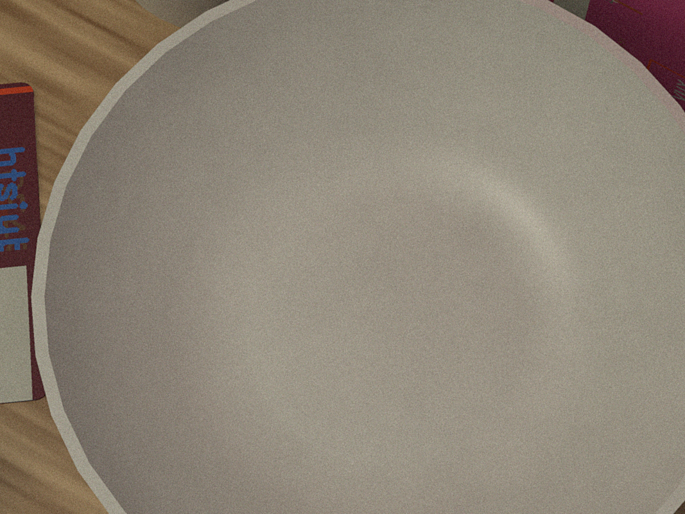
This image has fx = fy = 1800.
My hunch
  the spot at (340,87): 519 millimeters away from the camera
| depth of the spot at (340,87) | 454 millimeters. |
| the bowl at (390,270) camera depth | 449 millimeters. |
